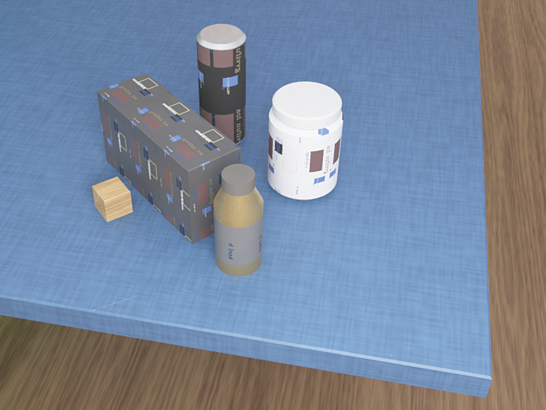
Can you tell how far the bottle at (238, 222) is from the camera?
689 mm
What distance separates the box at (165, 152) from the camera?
726 mm
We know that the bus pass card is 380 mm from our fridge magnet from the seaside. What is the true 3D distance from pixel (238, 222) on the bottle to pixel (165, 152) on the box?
104 mm
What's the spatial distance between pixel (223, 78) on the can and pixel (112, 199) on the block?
177 mm
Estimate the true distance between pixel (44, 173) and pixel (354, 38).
488 mm
